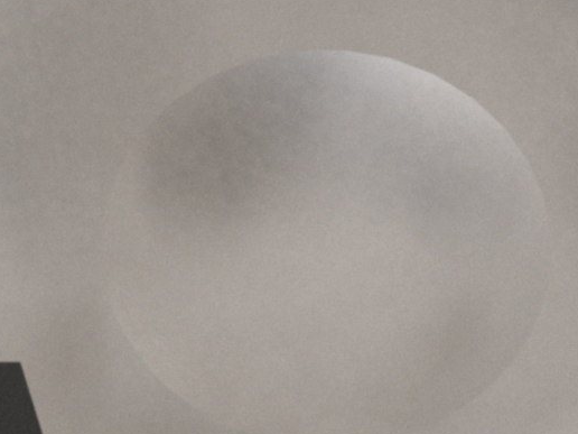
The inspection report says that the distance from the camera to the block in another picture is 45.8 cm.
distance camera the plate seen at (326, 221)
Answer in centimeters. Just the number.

11.7

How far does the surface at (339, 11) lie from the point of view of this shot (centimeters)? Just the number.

9.7

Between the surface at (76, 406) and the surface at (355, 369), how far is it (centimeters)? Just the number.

7.5

